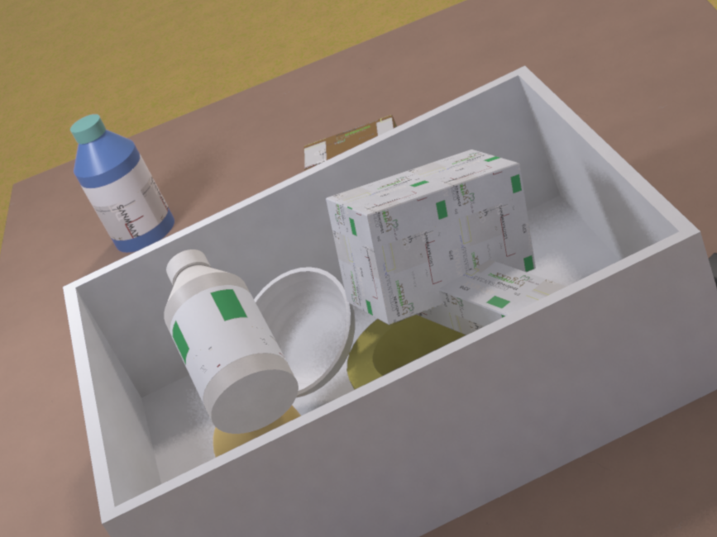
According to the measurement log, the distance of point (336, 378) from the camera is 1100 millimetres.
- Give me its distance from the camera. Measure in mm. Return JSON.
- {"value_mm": 1100}
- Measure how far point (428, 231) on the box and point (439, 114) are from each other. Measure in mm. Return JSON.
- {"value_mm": 183}
